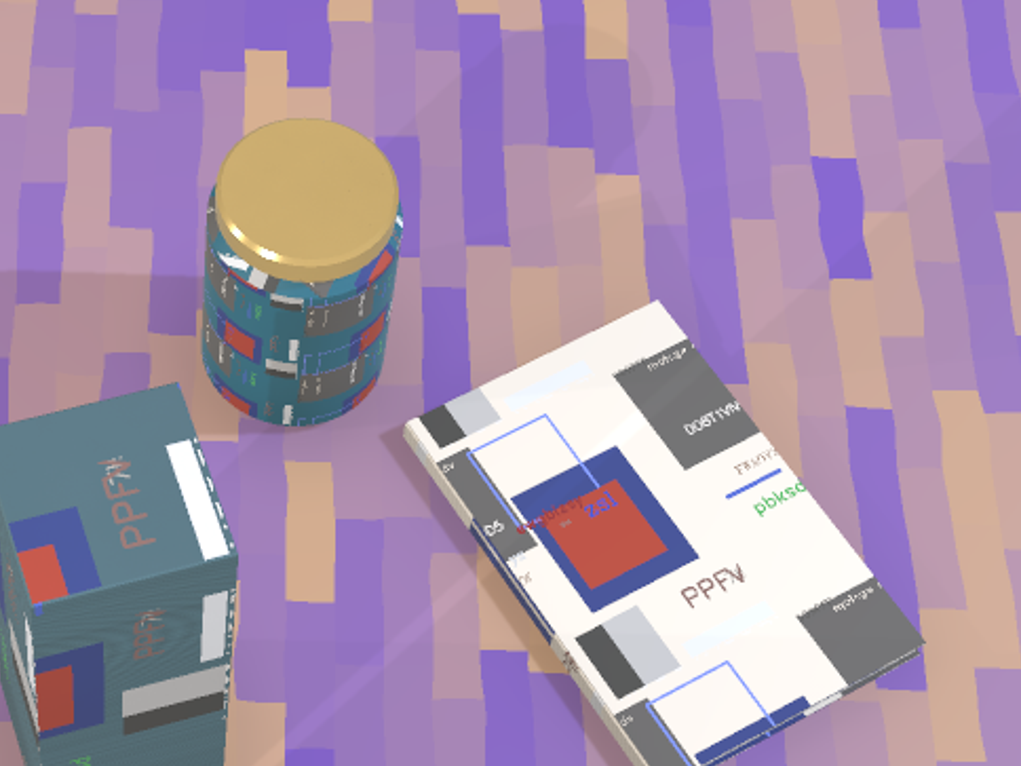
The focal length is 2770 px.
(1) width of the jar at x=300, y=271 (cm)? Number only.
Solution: 7.6
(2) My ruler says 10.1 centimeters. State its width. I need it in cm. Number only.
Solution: 10.1
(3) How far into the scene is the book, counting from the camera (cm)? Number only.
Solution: 151.8
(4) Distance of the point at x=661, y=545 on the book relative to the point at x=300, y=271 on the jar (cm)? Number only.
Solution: 26.2
